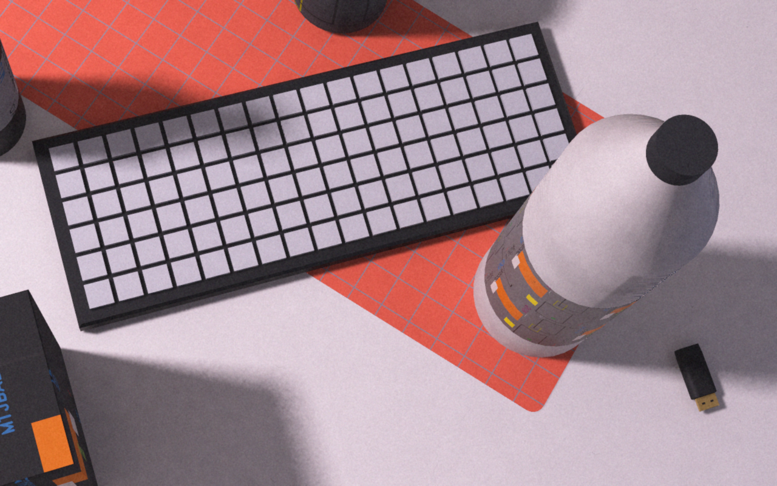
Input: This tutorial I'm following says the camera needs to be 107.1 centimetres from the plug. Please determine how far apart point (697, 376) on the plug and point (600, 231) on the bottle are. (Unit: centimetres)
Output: 27.3 centimetres.
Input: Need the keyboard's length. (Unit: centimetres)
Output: 35.7 centimetres.
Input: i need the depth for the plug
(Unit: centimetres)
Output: 93.9 centimetres.
